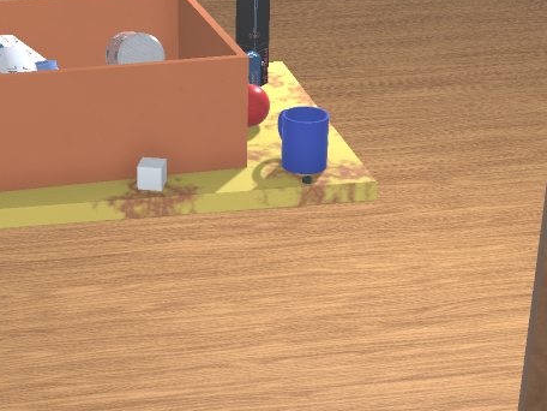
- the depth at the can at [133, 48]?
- about 1.68 m
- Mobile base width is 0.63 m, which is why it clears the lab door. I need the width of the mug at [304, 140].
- about 0.07 m
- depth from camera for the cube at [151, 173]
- about 1.54 m
